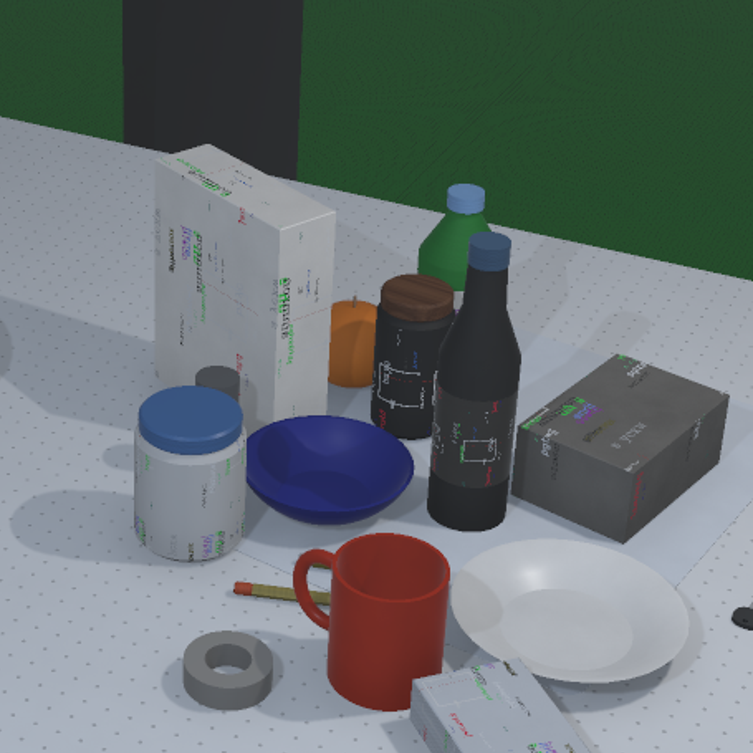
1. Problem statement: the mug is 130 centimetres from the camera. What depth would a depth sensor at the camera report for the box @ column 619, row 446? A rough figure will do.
150 centimetres.
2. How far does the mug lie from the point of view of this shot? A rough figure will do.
130 centimetres.
